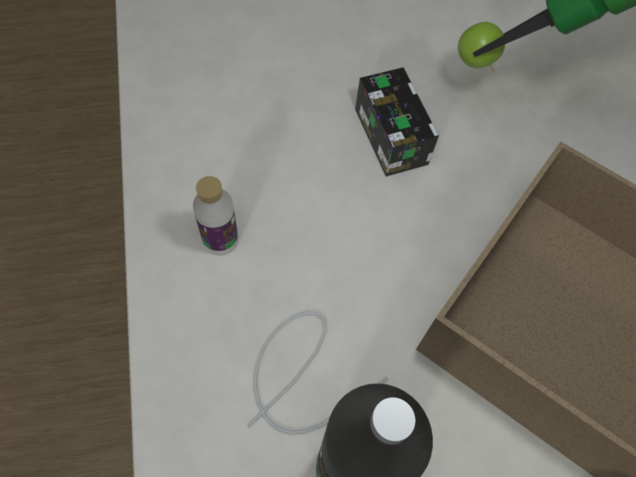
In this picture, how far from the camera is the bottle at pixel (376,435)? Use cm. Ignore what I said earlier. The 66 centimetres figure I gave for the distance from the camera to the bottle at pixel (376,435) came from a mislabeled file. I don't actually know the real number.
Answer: 44.5
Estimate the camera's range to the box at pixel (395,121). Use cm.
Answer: 85.1
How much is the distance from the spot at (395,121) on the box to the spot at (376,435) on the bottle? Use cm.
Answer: 51
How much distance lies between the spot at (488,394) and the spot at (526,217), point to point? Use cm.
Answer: 26.8
